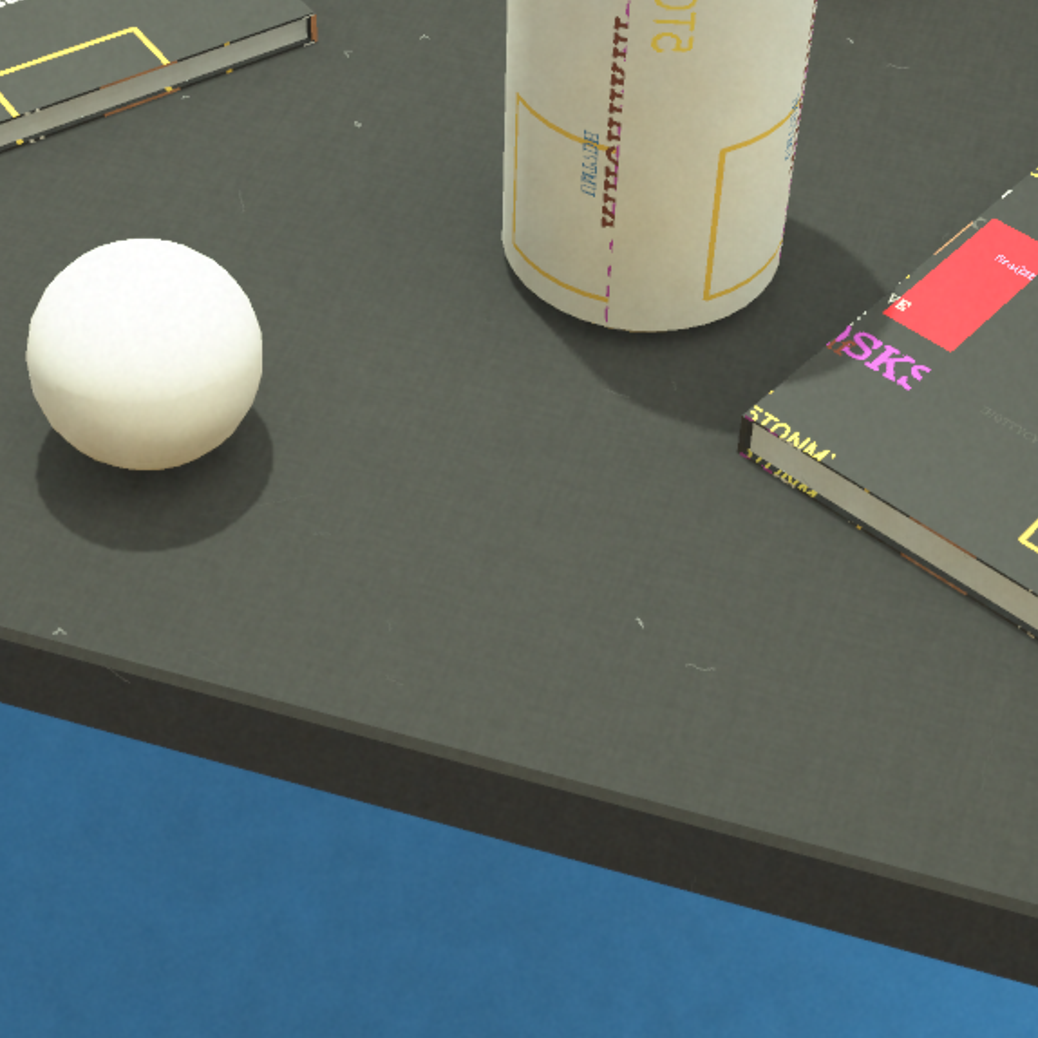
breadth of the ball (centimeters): 5.4
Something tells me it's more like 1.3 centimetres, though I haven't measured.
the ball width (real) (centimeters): 5.4
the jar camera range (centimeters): 50.5
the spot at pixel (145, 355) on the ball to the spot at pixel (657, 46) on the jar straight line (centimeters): 14
